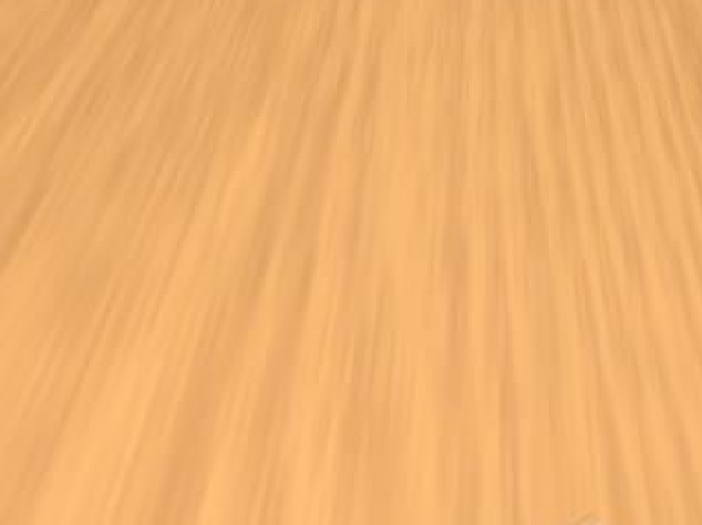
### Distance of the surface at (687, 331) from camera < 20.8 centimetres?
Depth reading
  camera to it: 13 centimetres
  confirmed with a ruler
Yes

